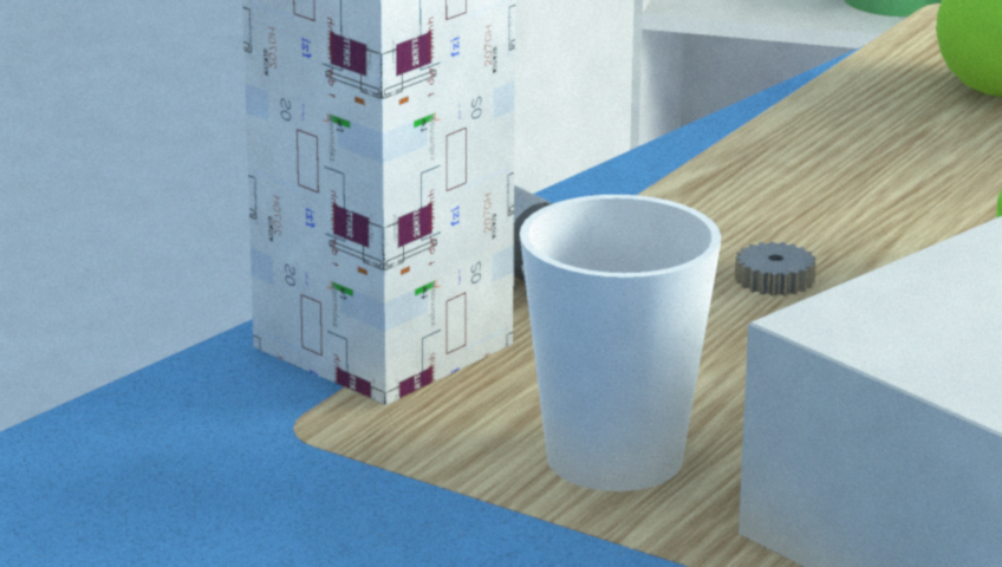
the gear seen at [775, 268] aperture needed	3.1cm
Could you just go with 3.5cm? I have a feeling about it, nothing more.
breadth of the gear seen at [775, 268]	3.1cm
